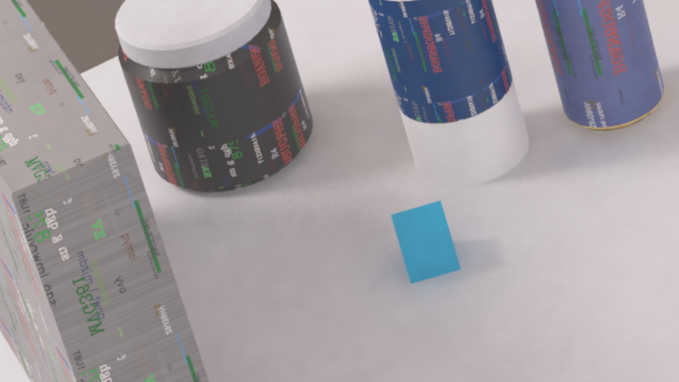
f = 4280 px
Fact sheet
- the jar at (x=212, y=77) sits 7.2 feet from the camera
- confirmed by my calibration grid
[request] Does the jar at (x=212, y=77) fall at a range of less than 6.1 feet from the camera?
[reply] Nope.
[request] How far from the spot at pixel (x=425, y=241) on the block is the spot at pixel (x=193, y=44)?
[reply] Approximately 0.6 feet.
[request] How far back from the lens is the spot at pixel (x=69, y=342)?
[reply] Approximately 6.3 feet.
